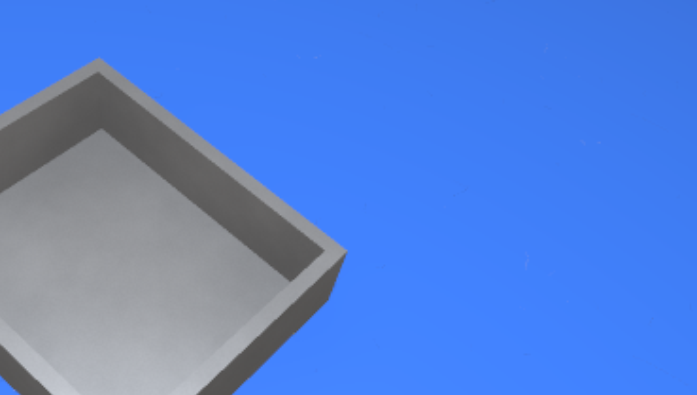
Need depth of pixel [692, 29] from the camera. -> That's 0.509 metres.
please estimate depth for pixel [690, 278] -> Approximately 0.378 metres.
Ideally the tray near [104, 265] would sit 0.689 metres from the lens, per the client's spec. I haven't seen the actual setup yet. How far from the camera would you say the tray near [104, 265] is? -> Depth: 0.306 metres.
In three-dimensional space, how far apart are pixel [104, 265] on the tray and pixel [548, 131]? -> Close to 0.244 metres.
